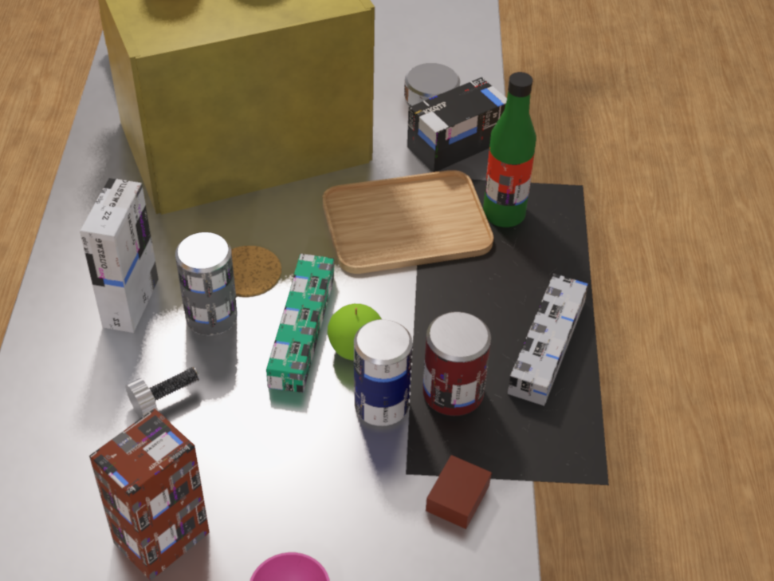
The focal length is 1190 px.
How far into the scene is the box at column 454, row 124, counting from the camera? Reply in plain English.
The camera sees the box at column 454, row 124 at a depth of 1.67 m.
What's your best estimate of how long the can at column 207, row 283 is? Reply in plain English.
The span of the can at column 207, row 283 along its longest direction is 0.13 m.
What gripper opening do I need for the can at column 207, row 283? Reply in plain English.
The can at column 207, row 283 measures 0.06 m across.
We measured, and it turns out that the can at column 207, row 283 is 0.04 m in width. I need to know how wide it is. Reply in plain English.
The width across the can at column 207, row 283 works out to 0.04 m.
